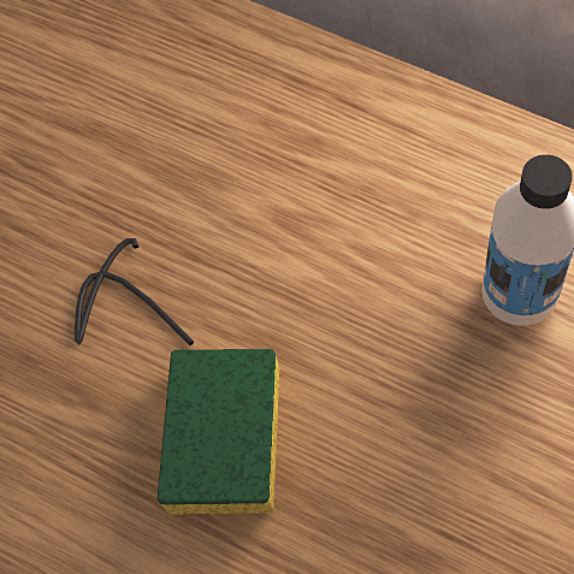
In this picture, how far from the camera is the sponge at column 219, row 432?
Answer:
Estimated at 0.601 meters.
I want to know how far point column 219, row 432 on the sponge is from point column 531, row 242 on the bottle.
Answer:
Around 0.233 meters.
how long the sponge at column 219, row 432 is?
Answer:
Maybe 0.111 meters.
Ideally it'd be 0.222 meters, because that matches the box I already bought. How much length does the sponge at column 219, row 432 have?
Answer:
I'd say 0.111 meters.
